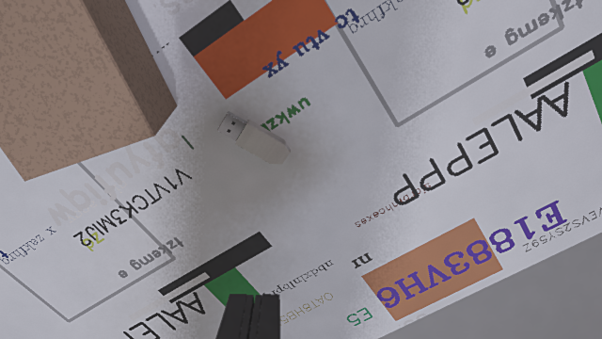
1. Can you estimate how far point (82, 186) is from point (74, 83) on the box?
9.5 cm.
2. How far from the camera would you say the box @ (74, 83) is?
18.8 cm.
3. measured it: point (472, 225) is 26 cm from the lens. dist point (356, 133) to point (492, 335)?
127.3 cm.
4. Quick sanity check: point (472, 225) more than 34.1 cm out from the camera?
Nope.
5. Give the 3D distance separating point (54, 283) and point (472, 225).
26.1 cm.
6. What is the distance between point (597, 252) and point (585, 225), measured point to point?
109.3 cm.
